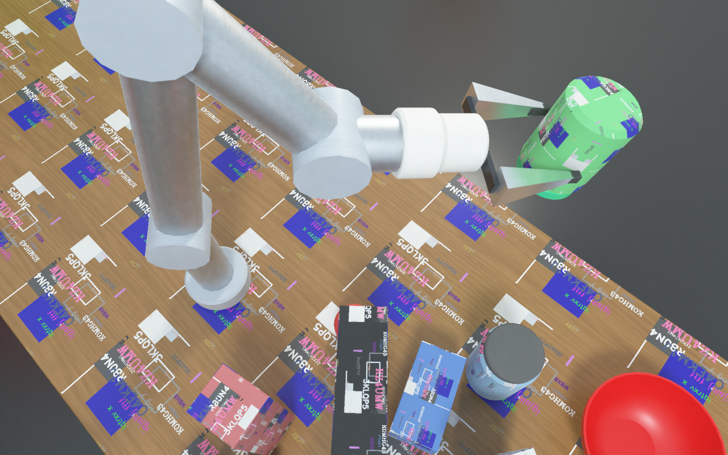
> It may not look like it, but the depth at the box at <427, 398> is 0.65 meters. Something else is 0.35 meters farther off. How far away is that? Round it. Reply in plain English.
That comes to 1 meter.
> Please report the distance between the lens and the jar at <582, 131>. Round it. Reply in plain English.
The range from the camera to the jar at <582, 131> is 0.49 meters.
